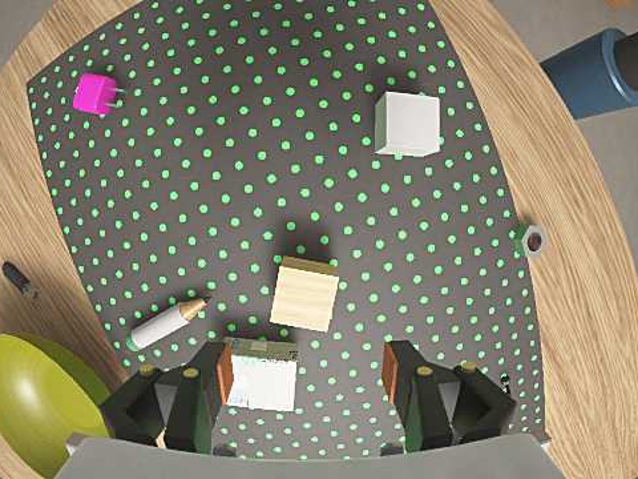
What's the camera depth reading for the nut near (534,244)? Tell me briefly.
About 0.247 m from the camera.
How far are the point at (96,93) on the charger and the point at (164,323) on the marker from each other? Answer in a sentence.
That's roughly 0.187 m.
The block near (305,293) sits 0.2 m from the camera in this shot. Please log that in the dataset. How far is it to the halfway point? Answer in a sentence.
Going by the figure you gave, it's 0.1 m.
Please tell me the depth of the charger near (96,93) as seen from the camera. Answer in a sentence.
The camera is 0.191 m from the charger near (96,93).
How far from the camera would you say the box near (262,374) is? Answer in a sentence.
It's 0.214 m away.
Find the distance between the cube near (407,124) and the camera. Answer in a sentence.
That's 0.19 m.
